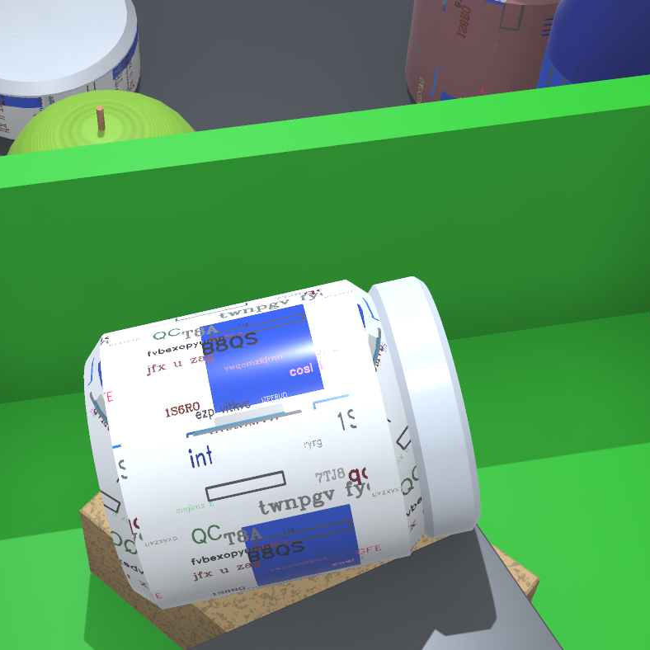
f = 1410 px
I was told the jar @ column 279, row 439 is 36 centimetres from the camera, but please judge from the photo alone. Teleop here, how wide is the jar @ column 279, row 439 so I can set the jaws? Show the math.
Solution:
Depth ≈ 35.3 cm
Endpoints: (98, 479), (462, 398)
Apparent size = sqrt((462 - 98)^2 + (479 - 398)^2) = 373 px
Actual size = depth * apparent size / focal length = 35.3 * 373 / 1410 = 9.3 cm
